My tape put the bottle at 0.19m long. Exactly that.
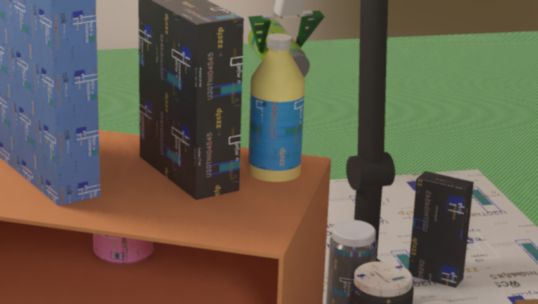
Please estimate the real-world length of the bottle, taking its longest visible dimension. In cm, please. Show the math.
Actual size: about 19.0 cm (your figure)
There's nothing to calculate: the length is 19.0 cm.
